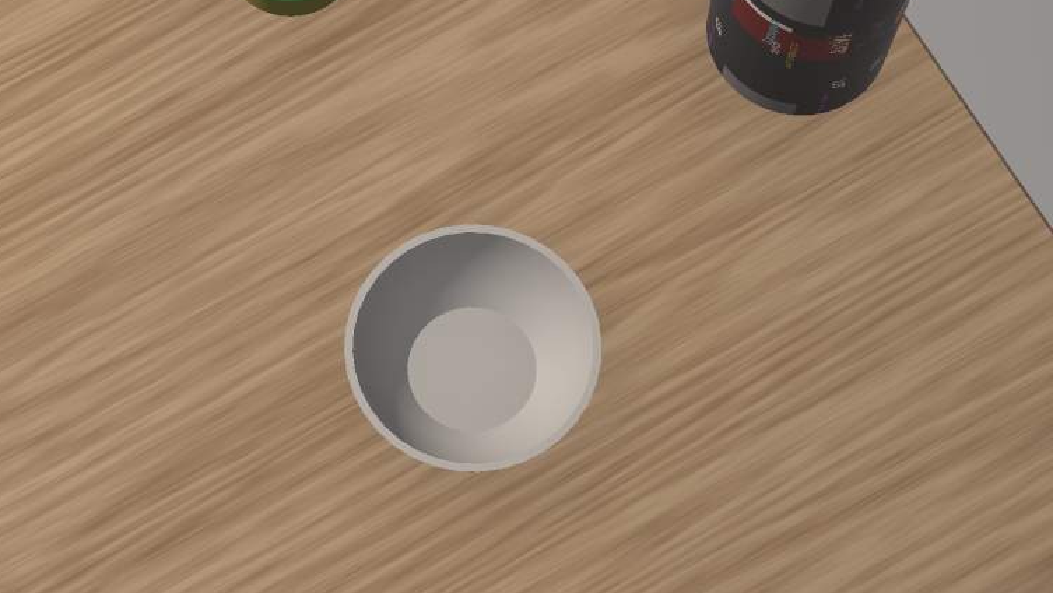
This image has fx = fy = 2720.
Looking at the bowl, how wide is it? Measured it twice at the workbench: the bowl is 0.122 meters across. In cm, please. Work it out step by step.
Actual size = 12.2 cm, as given
So the width is 12.2 cm.
